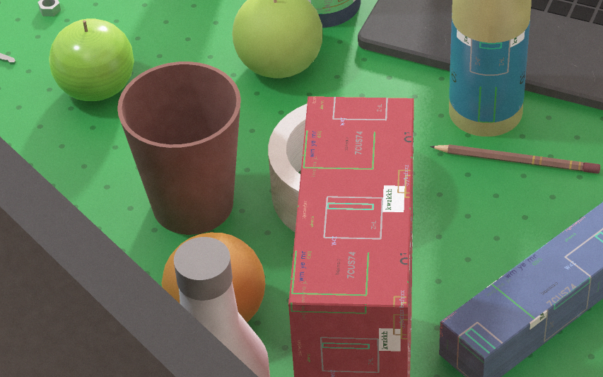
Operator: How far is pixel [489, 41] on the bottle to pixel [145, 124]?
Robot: 25.4cm
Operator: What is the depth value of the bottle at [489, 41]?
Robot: 116.5cm
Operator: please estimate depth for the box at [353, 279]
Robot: 87.3cm
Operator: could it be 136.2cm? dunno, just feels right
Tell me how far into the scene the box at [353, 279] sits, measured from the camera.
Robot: 87.3cm
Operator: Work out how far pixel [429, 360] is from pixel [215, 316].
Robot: 26.1cm
